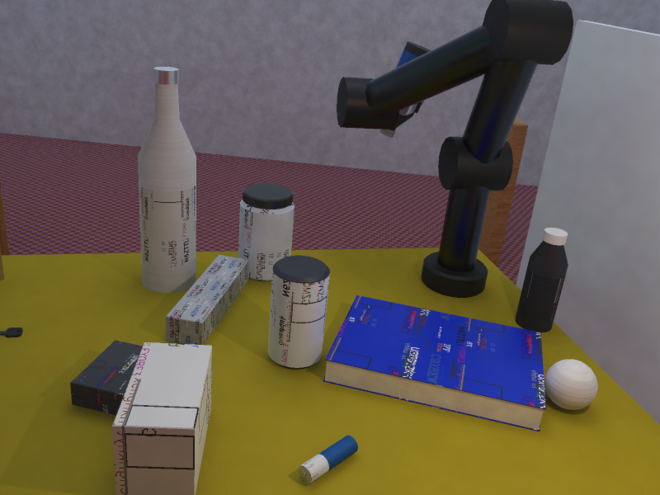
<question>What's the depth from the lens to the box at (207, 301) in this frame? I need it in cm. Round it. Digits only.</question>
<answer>83</answer>
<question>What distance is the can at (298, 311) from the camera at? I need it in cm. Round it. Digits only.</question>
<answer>74</answer>
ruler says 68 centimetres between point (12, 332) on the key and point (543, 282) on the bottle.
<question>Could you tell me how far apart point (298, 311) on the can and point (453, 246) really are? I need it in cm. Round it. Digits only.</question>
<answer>33</answer>
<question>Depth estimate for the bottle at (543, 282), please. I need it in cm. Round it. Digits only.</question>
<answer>88</answer>
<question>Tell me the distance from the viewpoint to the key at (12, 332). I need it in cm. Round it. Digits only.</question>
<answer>79</answer>
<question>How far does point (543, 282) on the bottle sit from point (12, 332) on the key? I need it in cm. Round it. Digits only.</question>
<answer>68</answer>
